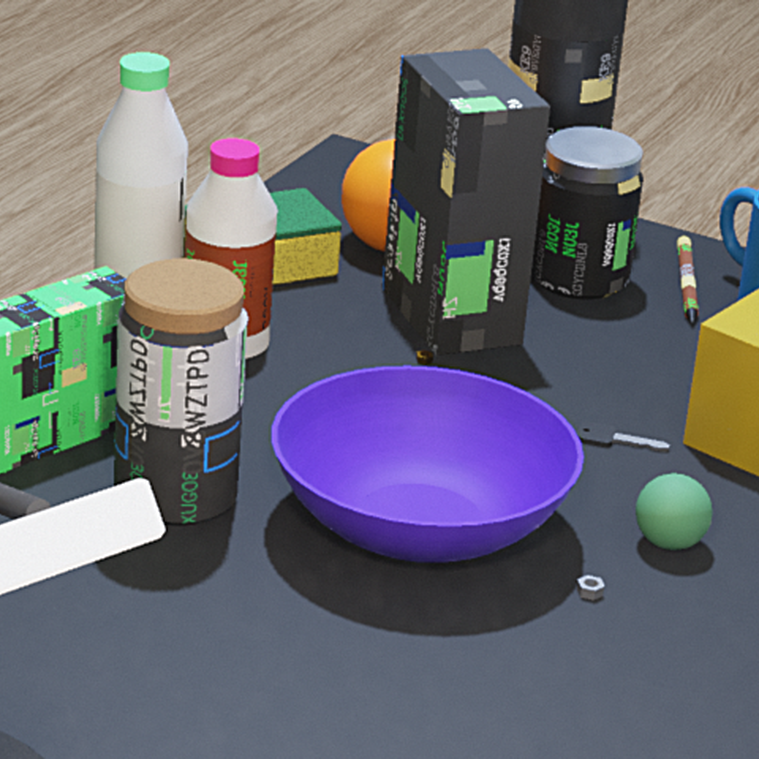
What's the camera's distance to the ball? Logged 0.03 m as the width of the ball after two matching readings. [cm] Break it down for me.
True size = 3.0 cm (as stated)
Edges: (636, 512), (712, 512)
Apparent size = 712 - 636 = 76 px
Focal length: about 2630 px
Depth = focal length * true size / apparent size = 2630 * 3.0 / 76 = 103.8 cm
